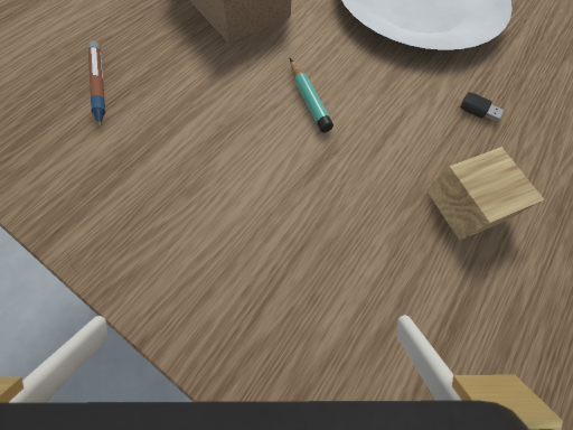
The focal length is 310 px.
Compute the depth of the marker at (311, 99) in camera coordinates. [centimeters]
Approximately 25.8 centimetres
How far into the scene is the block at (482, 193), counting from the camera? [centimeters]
Approximately 20.1 centimetres
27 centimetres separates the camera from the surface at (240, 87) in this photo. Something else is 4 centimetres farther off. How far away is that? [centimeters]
31 centimetres
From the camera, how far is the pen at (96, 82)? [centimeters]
Approximately 25.3 centimetres
